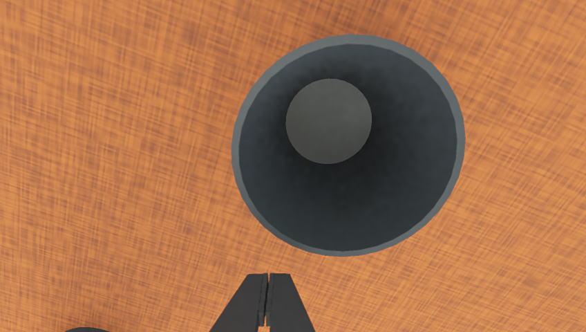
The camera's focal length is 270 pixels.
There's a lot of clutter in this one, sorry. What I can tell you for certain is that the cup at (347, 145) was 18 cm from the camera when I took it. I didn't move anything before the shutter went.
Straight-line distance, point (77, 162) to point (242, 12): 15.9 cm.
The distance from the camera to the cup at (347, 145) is 18 cm.
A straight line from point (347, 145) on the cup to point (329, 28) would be 7.2 cm long.
